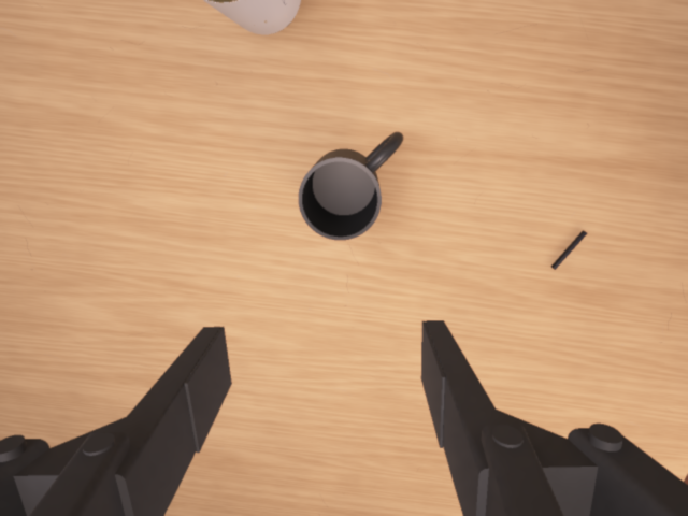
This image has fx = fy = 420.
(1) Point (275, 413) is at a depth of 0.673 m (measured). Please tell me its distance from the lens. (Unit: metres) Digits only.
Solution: 0.673
